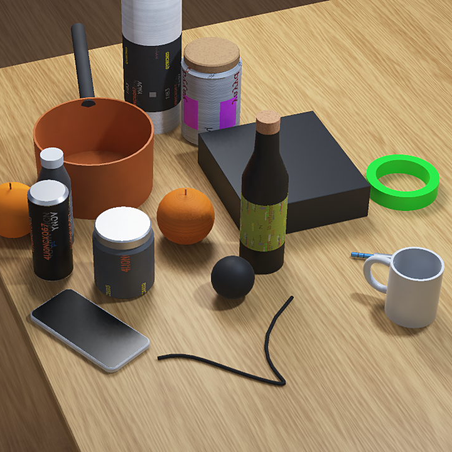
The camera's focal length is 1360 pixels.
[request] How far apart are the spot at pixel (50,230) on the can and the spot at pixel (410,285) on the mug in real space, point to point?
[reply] A string stretched from the spot at pixel (50,230) on the can to the spot at pixel (410,285) on the mug would measure 0.46 m.
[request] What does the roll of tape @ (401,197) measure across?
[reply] The width across the roll of tape @ (401,197) works out to 0.1 m.
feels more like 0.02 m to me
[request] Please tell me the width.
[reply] The roll of tape @ (401,197) has a width of 0.1 m.
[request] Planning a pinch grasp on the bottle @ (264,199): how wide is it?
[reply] The bottle @ (264,199) measures 0.06 m across.
